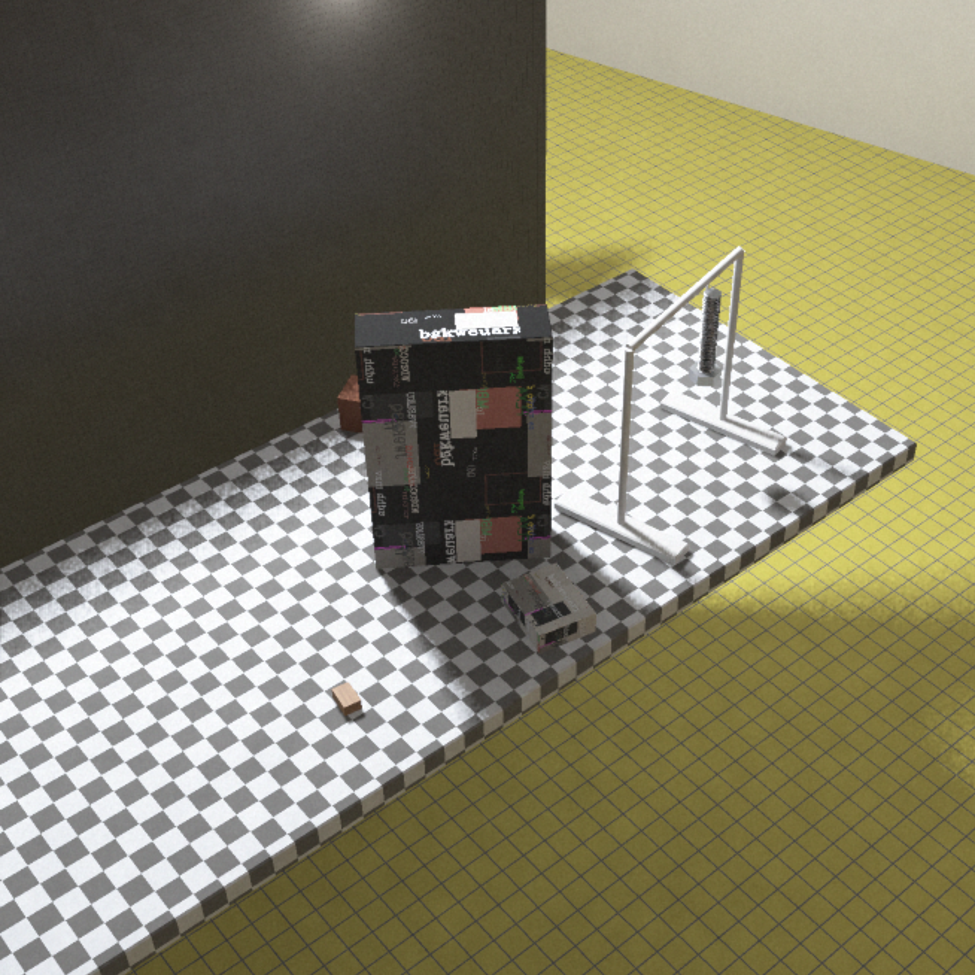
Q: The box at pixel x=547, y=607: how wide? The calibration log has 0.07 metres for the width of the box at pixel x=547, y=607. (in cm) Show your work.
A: True size = 7.0 cm (given)
Answer: 7.0 cm
